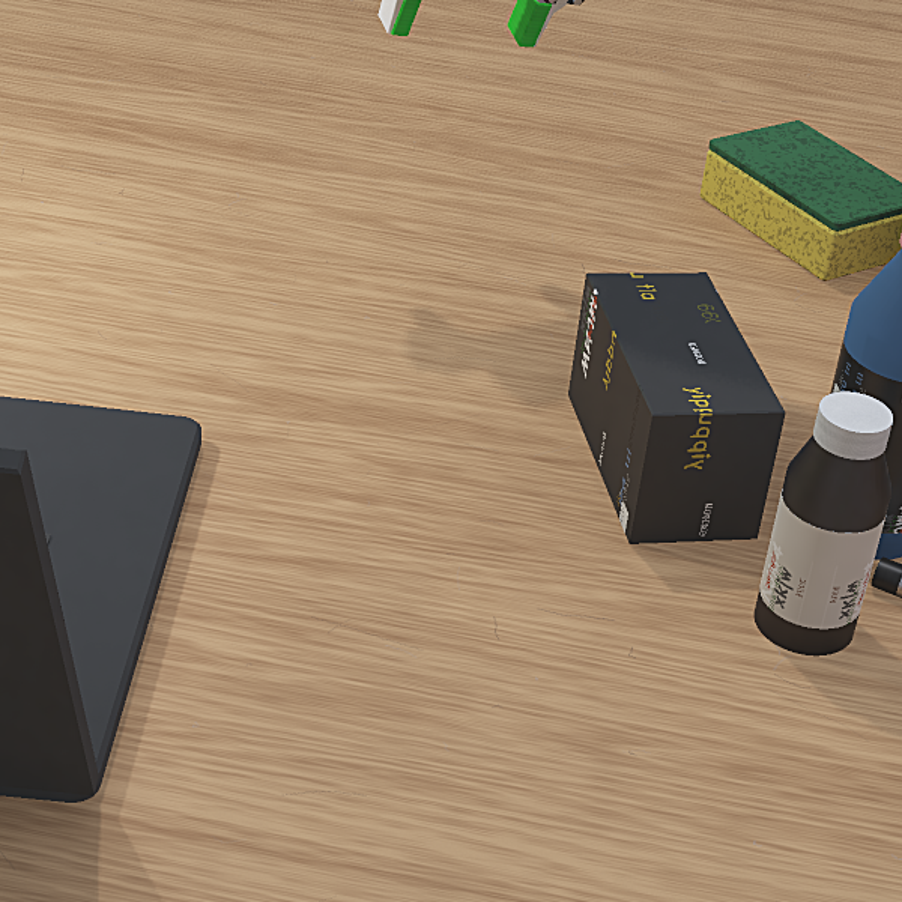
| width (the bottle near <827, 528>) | 1.7 inches |
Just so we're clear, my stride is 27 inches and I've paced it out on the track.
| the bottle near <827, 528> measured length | 4.6 inches |
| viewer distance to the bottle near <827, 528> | 31.6 inches |
